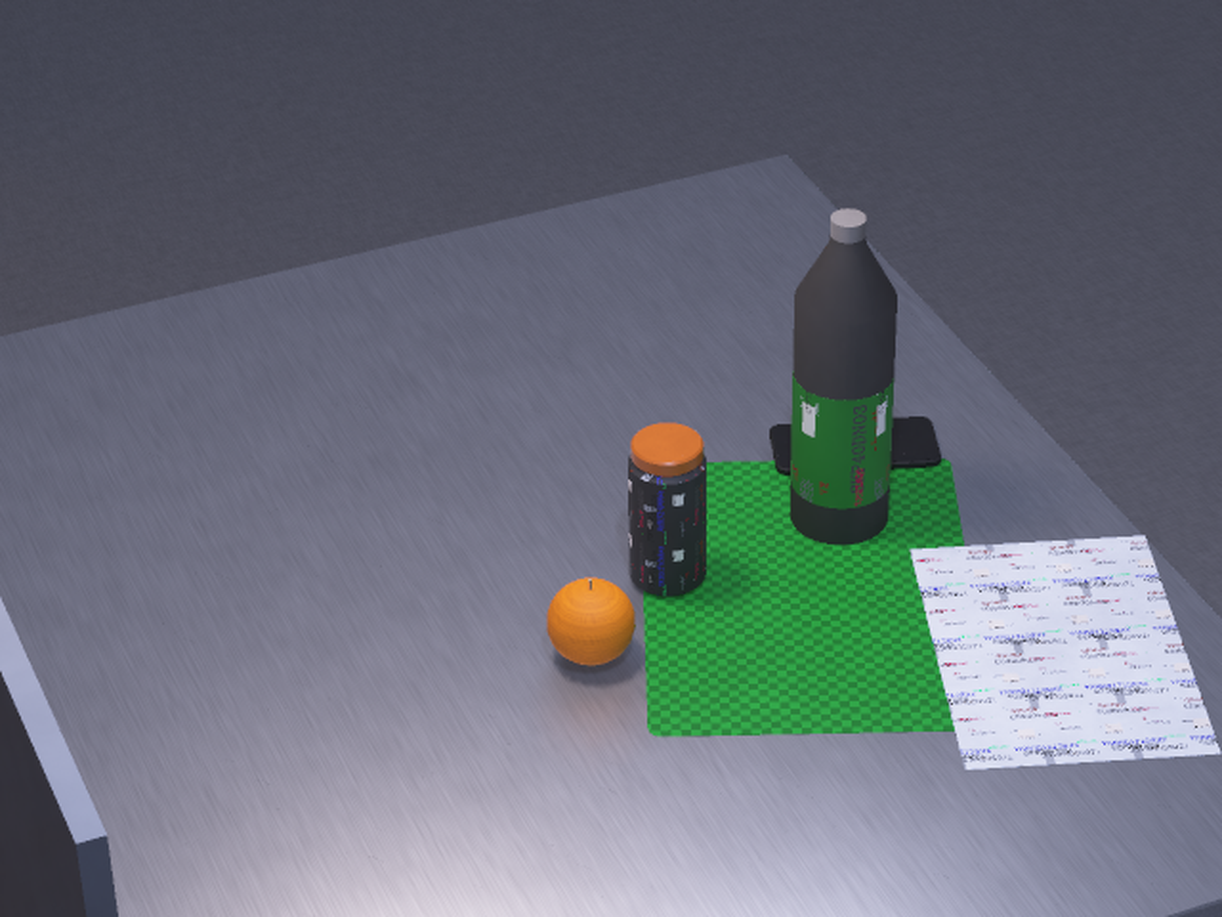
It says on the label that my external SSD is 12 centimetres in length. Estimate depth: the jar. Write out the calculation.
Real span ≈ 15.4 cm
Edges: (667, 423), (667, 597)
Span in the image = 597 − 423 = 174 px
Focal length ≈ 3300 px
Depth = focal length × real span ÷ span in the image = 3300 × 15.4 ÷ 174 = 292.1 cm
